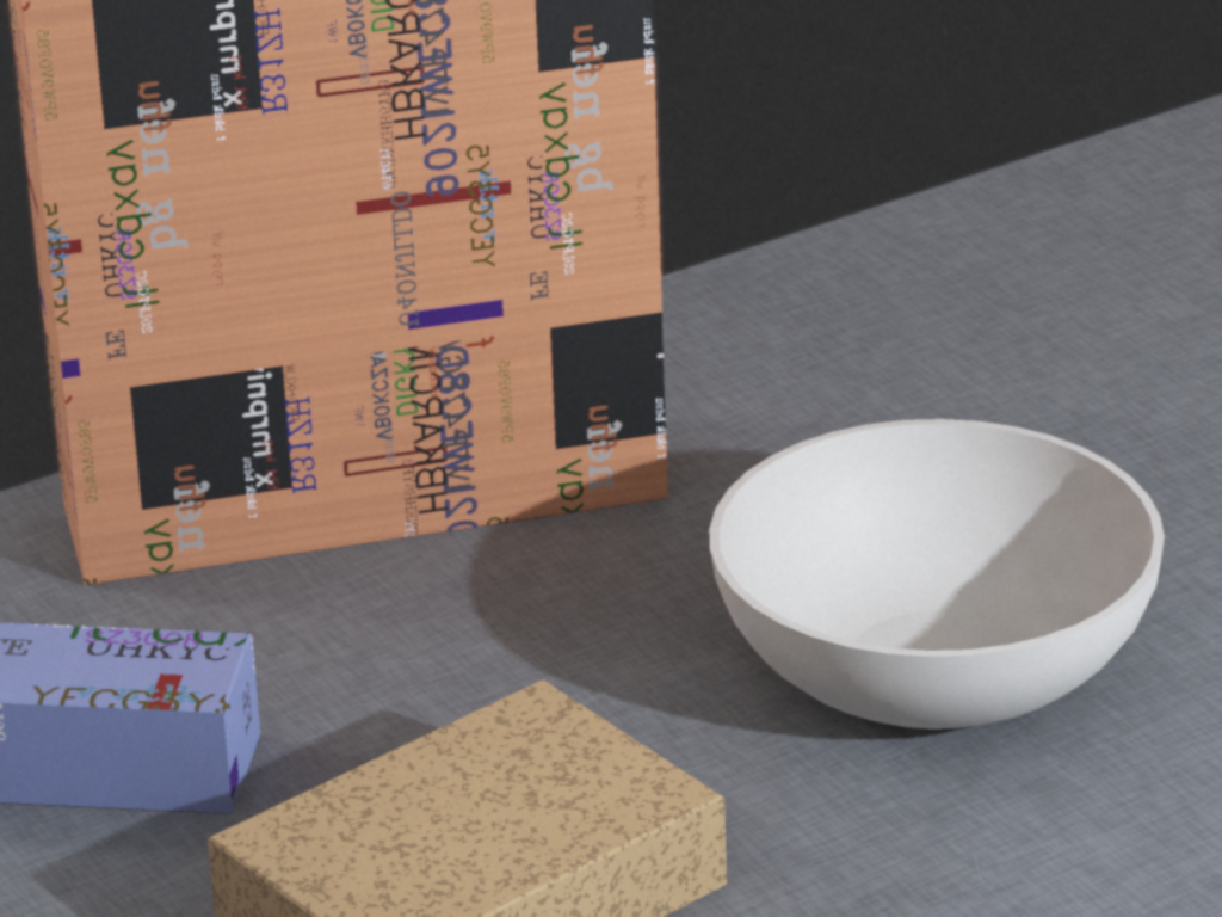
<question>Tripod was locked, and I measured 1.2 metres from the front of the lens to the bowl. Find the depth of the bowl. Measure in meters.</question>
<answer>1.2 metres.</answer>
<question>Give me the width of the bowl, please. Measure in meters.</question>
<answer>Approximately 0.11 metres.</answer>
